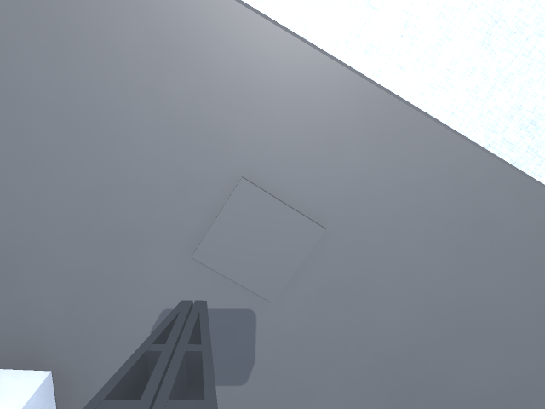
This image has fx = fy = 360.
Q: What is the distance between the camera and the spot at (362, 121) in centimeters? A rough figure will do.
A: 20 centimetres, roughly.
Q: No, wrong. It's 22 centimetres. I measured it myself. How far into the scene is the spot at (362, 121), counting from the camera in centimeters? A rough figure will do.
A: 22 centimetres.
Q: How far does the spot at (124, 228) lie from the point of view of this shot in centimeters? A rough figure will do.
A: The camera is 24 centimetres from the spot at (124, 228).
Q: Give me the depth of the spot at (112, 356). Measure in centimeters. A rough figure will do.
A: 27 centimetres from the camera.
